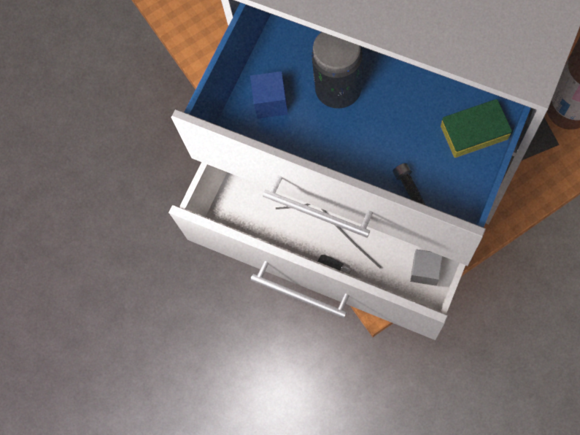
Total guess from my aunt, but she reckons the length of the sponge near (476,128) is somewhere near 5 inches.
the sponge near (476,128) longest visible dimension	3.6 inches.
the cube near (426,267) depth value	46.5 inches.
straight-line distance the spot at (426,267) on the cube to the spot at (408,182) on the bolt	6.1 inches.
